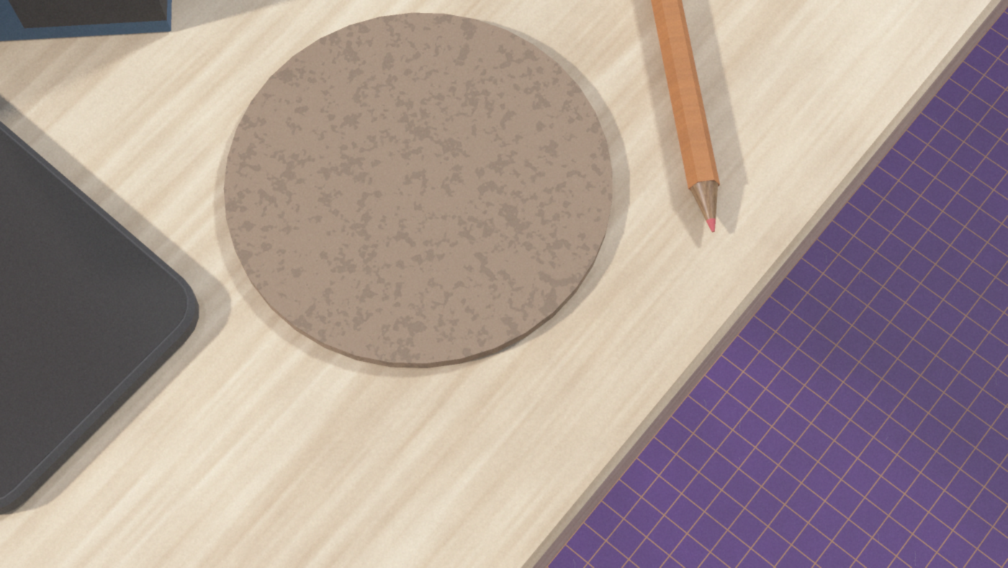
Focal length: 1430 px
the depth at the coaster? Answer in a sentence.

That's 385 millimetres.

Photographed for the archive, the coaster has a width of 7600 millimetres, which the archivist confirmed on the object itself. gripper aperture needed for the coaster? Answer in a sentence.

It looks closer to 104 millimetres, so I'd double-check that 7600 millimetres.

